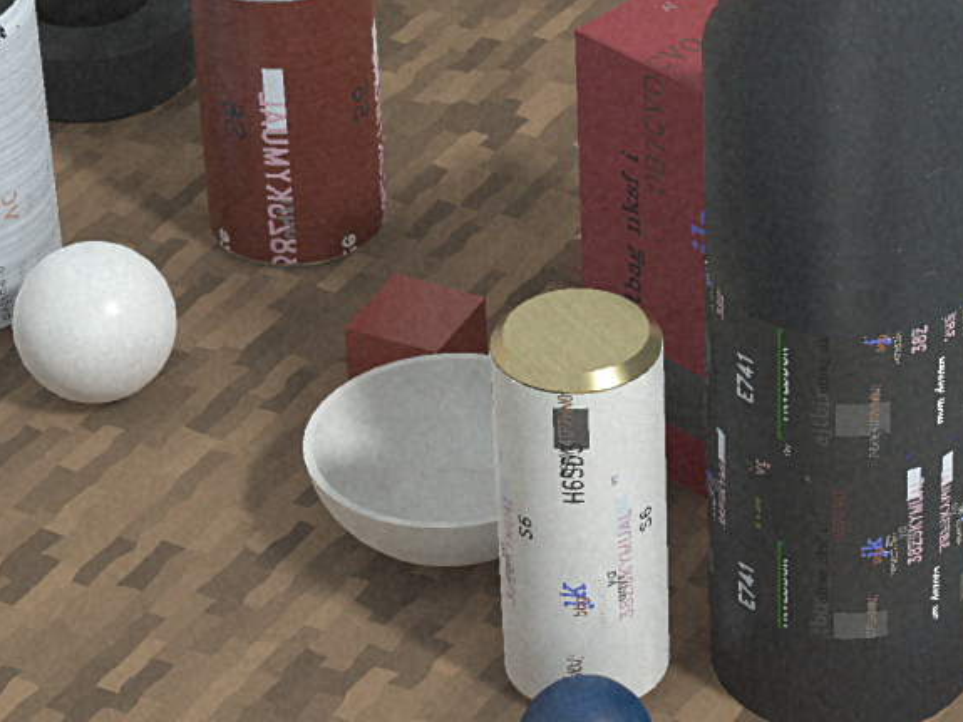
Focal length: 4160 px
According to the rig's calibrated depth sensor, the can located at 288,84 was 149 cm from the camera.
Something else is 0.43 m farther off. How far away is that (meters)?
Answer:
1.92 m
